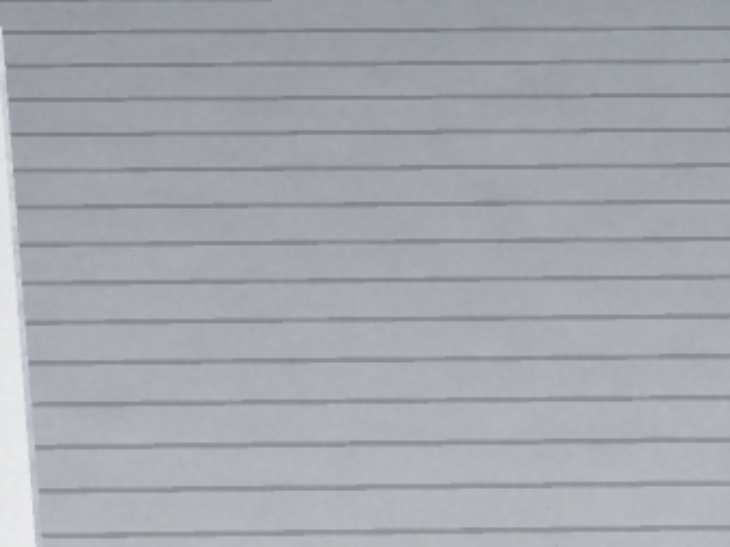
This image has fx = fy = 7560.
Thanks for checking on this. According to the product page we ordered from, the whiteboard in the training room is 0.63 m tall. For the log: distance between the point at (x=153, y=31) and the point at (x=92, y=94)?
0.11 m
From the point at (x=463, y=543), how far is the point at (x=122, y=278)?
0.4 m
